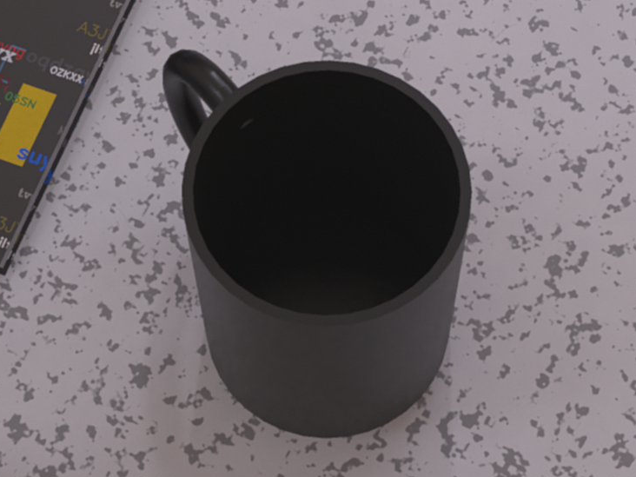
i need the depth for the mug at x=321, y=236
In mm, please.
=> 595 mm
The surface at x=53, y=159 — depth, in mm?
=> 608 mm
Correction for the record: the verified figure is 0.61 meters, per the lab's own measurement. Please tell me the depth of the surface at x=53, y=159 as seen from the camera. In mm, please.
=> 610 mm
